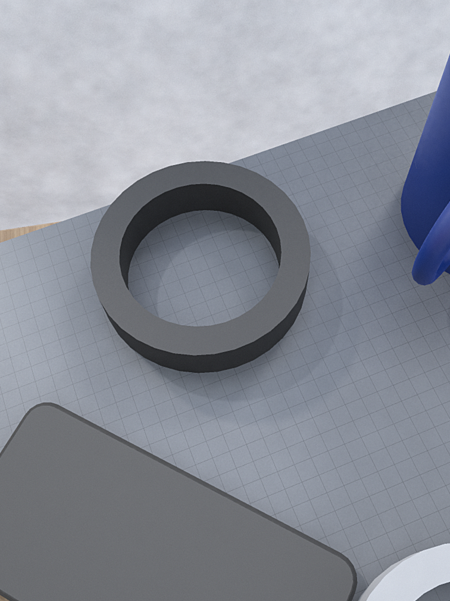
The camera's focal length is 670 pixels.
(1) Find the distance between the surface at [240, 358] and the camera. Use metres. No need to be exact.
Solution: about 0.31 m
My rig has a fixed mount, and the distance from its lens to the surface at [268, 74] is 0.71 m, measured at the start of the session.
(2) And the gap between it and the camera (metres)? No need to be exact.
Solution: 0.71 m
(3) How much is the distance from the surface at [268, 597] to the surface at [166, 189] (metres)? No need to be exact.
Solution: about 0.19 m
